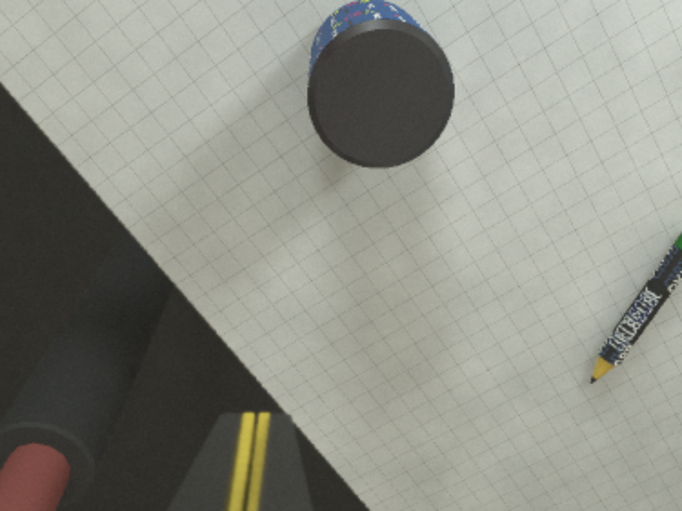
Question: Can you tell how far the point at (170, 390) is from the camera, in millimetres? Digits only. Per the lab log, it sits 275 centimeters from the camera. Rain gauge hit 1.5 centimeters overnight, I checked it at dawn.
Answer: 2750

